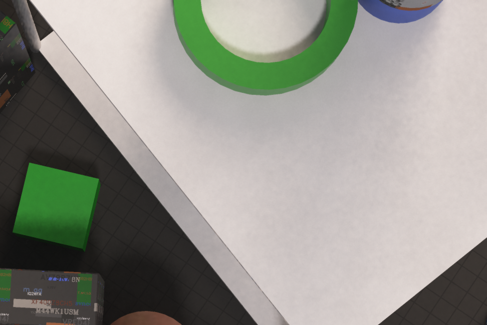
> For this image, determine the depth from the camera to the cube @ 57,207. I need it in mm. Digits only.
1203
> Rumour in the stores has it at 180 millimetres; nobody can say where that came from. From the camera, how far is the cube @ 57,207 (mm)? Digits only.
1203
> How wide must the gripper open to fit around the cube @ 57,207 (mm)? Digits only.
53
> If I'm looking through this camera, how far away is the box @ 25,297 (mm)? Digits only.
1071
